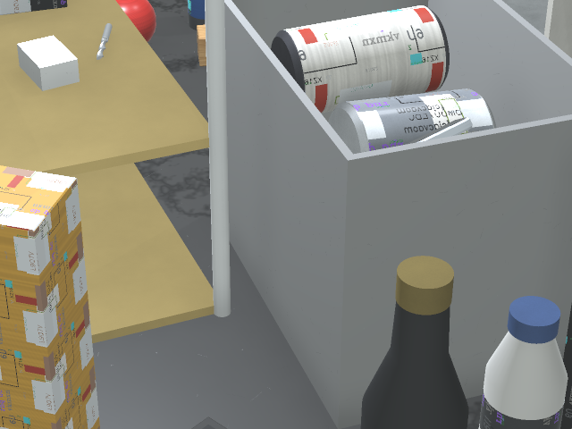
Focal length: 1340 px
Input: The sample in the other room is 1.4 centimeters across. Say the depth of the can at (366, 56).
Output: Measured from the camera, the can at (366, 56) is 98.5 centimeters away.
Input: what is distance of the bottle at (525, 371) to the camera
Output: The camera sees the bottle at (525, 371) at a depth of 80.5 centimeters.
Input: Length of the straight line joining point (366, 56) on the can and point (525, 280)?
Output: Straight-line distance, point (366, 56) on the can to point (525, 280): 19.9 centimeters.
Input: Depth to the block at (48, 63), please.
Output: The scene depth at the block at (48, 63) is 102.7 centimeters.
